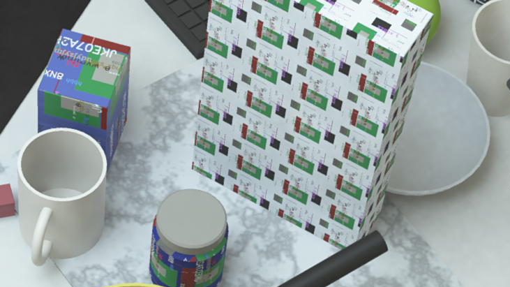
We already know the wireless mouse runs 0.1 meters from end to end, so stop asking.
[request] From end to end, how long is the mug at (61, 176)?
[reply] approximately 0.13 meters
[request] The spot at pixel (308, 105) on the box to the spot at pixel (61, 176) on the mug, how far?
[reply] approximately 0.27 meters
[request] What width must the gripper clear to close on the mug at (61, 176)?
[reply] approximately 0.08 meters
